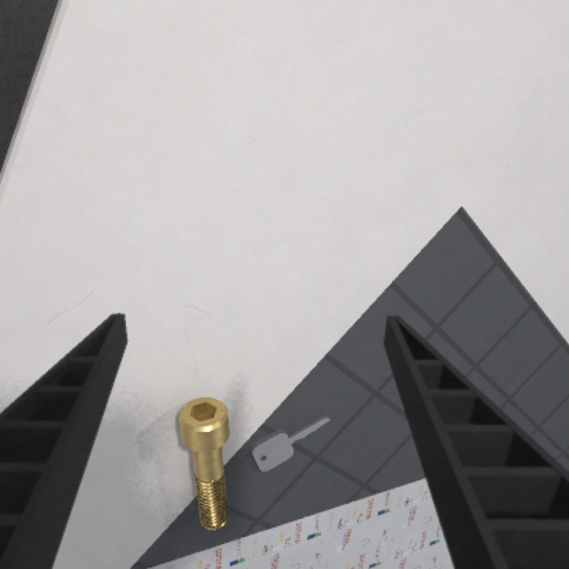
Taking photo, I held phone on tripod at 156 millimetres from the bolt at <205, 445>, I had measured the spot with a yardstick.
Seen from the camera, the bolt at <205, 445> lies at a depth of 156 millimetres.
